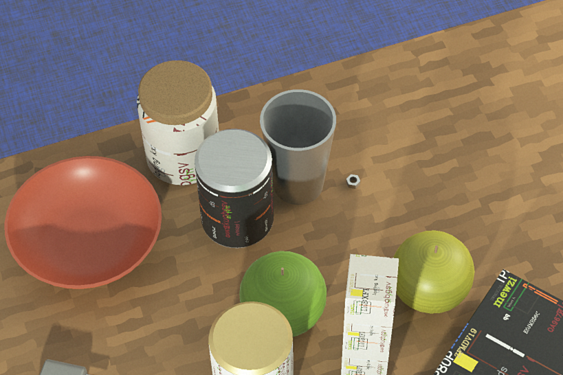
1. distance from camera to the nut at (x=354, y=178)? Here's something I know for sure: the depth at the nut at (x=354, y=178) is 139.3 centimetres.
The camera is 139.3 centimetres from the nut at (x=354, y=178).
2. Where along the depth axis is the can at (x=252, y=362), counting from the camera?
That's 115.7 centimetres.
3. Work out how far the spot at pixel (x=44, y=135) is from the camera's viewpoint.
226.5 centimetres.
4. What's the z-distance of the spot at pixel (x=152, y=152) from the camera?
That's 135.8 centimetres.
